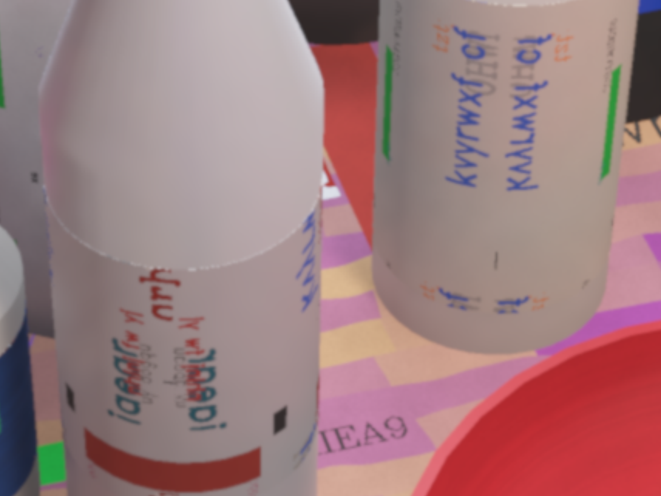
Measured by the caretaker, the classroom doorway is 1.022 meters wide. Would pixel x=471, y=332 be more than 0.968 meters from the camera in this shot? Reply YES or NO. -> NO.
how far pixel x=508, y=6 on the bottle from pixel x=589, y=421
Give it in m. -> 0.101
